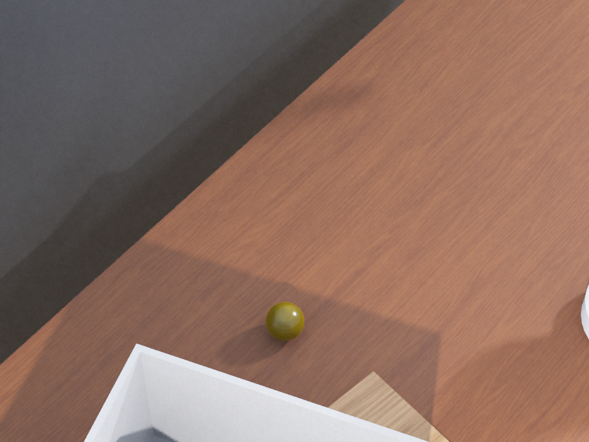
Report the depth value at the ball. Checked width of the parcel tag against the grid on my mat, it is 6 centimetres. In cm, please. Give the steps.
Actual size ≈ 4.2 cm
Edge pixels: (265, 321), (304, 321)
Size in the image = 304 - 265 = 39 px
Focal length ≈ 1350 px
Distance = focal length × actual size / size in the image = 1350 × 4.2 / 39 = 145.4 cm
